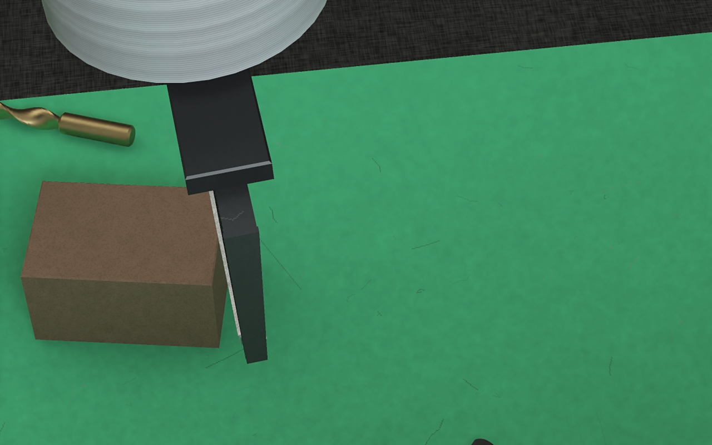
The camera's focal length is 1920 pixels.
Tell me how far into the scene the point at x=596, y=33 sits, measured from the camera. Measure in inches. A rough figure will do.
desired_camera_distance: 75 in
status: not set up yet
88 in.
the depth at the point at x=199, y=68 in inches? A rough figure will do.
17 in.
